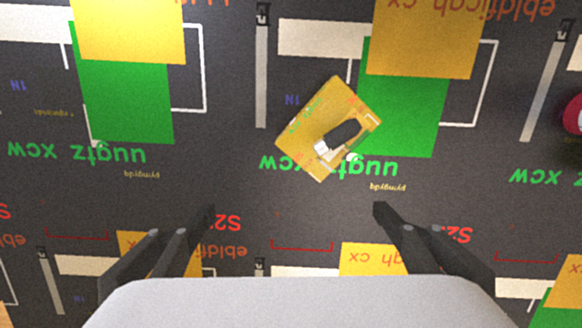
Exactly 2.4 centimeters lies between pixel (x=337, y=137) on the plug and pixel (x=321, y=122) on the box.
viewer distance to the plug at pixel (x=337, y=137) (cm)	21.3
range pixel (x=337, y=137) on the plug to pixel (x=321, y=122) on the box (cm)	2.4
